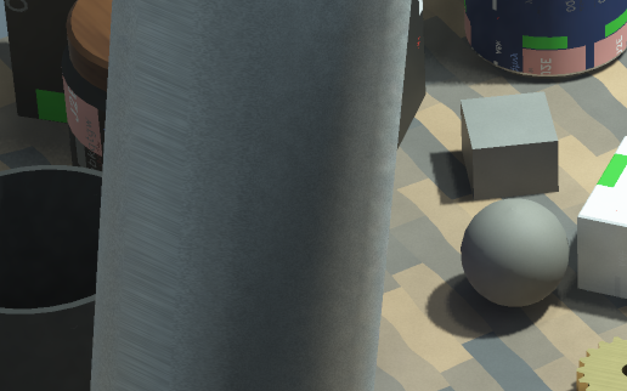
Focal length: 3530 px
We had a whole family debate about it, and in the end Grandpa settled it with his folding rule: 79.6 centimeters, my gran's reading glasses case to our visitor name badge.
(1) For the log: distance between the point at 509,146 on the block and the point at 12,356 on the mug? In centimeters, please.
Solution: around 26.6 centimeters
